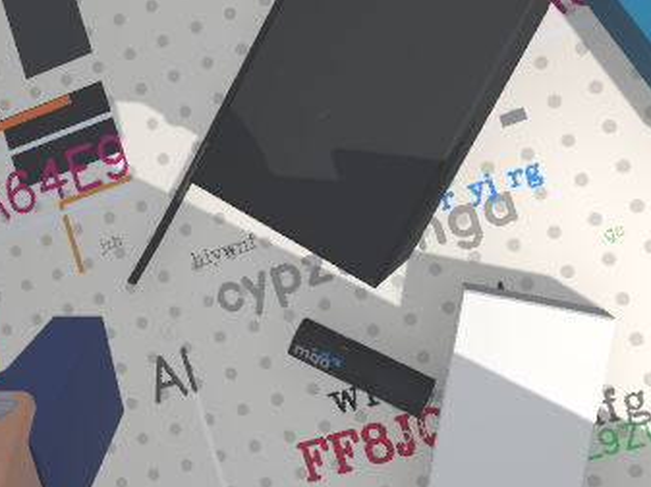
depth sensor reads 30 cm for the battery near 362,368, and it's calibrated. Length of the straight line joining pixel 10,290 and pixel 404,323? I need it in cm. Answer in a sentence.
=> Taking depth into account, pixel 10,290 and pixel 404,323 are 20.1 cm apart.
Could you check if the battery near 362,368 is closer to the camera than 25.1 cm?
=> no
